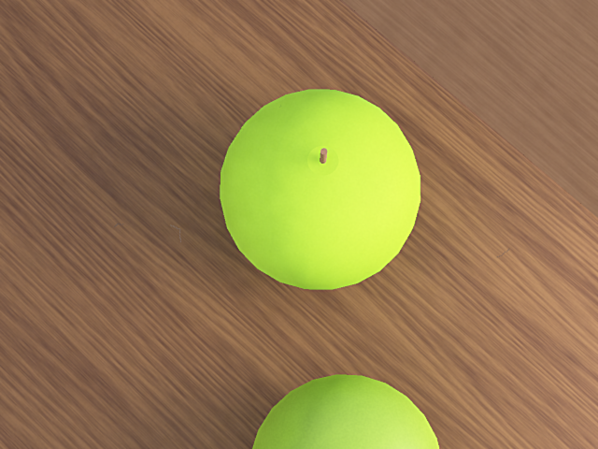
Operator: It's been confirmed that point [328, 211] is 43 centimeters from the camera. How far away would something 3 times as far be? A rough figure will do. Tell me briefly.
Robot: That comes to 129 centimeters.
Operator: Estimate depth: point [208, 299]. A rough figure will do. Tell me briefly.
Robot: That's 50 centimeters.
